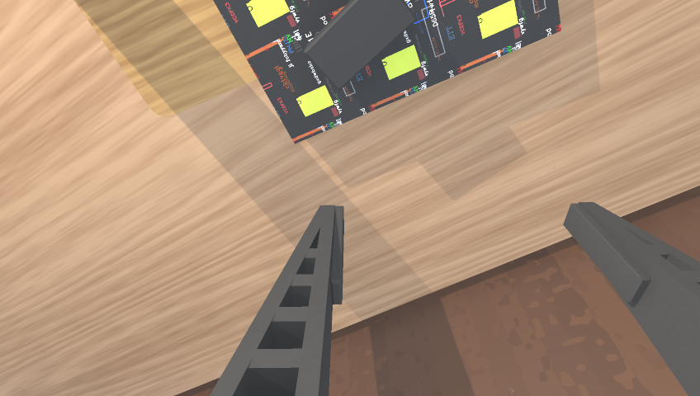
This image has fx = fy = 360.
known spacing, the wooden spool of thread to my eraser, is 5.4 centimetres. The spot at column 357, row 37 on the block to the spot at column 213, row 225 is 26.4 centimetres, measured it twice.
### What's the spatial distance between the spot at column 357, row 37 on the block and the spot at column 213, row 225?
26.4 centimetres

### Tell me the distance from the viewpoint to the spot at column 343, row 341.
51.1 centimetres from the camera.

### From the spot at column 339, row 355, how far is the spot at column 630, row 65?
It comes to 45.5 centimetres.

